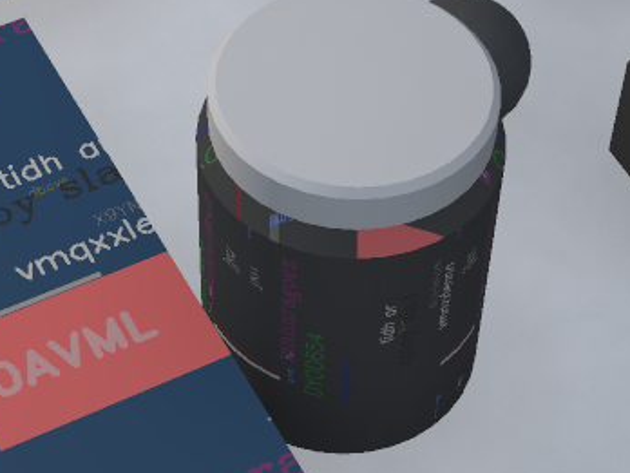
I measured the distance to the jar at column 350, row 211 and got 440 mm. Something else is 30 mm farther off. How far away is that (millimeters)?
470 mm
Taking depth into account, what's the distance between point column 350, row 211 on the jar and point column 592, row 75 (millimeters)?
198 mm
